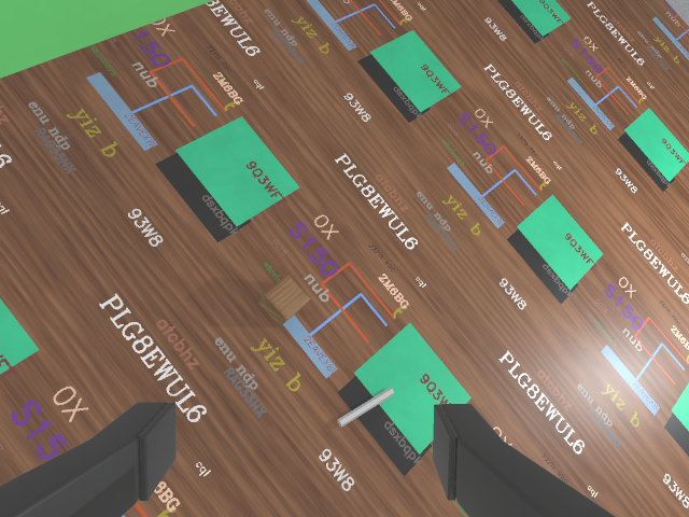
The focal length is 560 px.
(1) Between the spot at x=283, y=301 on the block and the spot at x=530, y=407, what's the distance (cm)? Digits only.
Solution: 24.7
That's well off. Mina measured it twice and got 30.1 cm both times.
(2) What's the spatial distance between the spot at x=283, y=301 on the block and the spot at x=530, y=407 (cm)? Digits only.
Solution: 30.1
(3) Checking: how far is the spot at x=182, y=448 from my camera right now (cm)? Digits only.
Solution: 48.3
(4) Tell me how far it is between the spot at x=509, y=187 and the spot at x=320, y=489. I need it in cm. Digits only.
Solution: 43.4
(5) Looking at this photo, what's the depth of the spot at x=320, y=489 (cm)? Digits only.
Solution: 50.7
